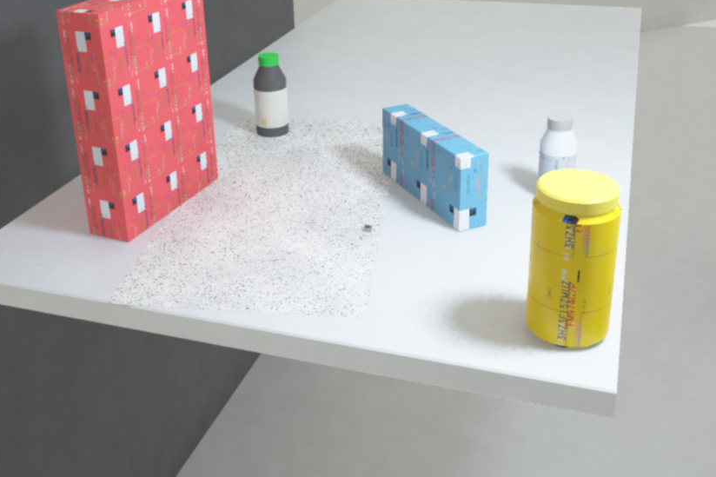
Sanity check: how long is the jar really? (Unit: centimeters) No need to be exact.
Probably 16 centimetres.
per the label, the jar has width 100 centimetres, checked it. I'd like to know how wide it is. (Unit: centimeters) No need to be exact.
That 100 centimetres doesn't fit this picture. I'd estimate 7 centimetres.
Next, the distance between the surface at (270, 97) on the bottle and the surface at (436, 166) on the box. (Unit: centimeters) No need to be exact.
Roughly 34 centimetres in a straight line.
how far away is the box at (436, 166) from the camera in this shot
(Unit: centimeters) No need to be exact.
The camera is 102 centimetres from the box at (436, 166).
